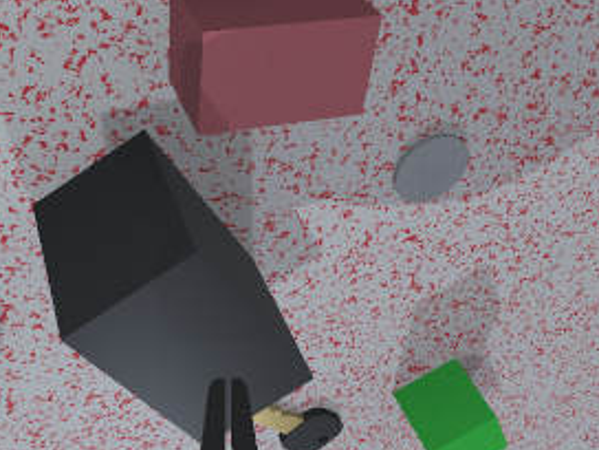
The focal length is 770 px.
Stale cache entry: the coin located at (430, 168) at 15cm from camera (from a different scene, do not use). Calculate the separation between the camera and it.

I'd say 20.9cm.

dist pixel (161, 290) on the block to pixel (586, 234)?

They're about 16.9cm apart.

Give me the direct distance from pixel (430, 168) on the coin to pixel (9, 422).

I'd say 13.7cm.

